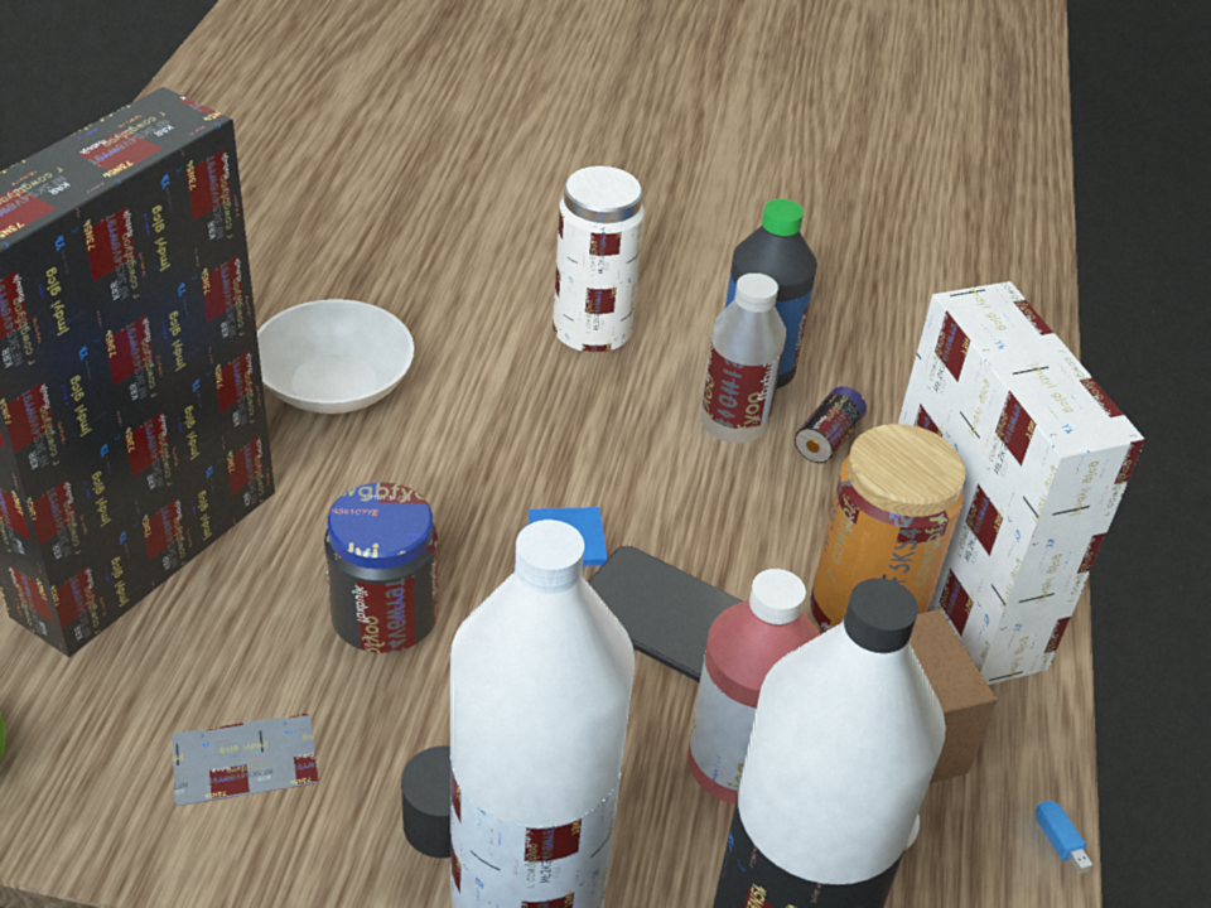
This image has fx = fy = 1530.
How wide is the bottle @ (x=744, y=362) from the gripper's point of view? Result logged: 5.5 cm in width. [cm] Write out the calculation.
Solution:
Physical size ≈ 5.5 cm (as stated)
Answer: 5.5 cm
